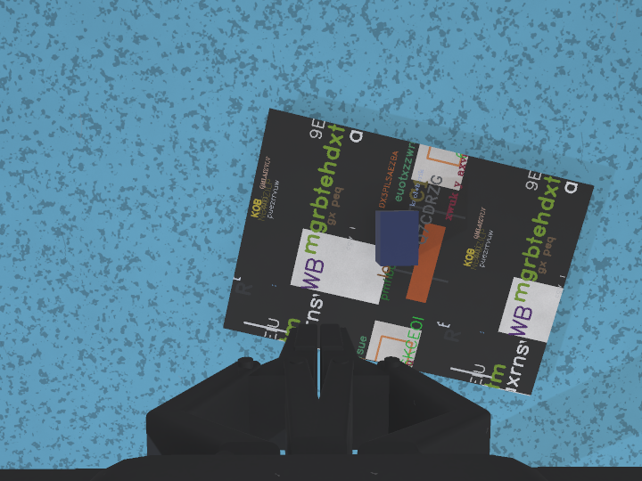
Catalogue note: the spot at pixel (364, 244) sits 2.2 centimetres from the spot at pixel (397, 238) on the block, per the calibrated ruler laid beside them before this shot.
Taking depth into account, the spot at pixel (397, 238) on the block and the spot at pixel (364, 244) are 2.2 centimetres apart.
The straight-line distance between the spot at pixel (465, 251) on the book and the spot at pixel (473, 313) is 3.4 centimetres.
